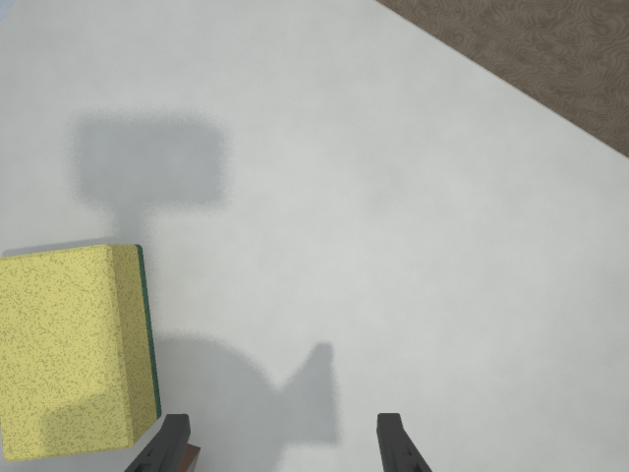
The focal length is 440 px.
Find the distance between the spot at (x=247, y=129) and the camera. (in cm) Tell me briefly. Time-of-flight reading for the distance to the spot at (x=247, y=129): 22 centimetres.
That's given as 22 centimetres.
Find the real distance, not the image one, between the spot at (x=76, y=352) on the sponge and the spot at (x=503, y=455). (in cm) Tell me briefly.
It comes to 20.3 centimetres.
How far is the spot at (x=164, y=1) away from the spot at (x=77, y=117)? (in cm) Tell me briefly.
I get 7.4 centimetres.
